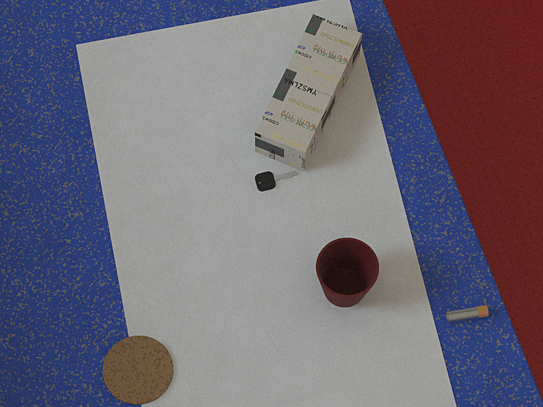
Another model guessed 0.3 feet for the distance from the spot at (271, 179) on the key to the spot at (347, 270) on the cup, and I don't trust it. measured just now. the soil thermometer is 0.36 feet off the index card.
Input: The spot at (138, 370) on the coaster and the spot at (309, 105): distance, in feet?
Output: Measured point to point, the spot at (138, 370) on the coaster and the spot at (309, 105) are 1.3 feet apart.
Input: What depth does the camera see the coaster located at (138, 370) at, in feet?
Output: The camera is separated from the coaster located at (138, 370) by 5.7 feet.
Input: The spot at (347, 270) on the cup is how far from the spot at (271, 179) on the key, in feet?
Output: As the crow flies, the spot at (271, 179) on the key to the spot at (347, 270) on the cup is 0.5 feet.
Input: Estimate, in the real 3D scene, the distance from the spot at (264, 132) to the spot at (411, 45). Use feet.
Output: Taking depth into account, the spot at (264, 132) and the spot at (411, 45) are 3.2 feet apart.
